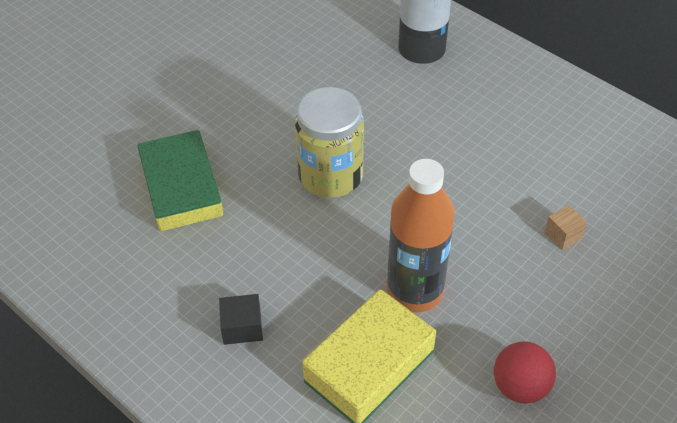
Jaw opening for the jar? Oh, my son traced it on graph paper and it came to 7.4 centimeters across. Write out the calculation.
Real size = 7.4 cm (given)
There's nothing to calculate: the width is 7.4 cm.
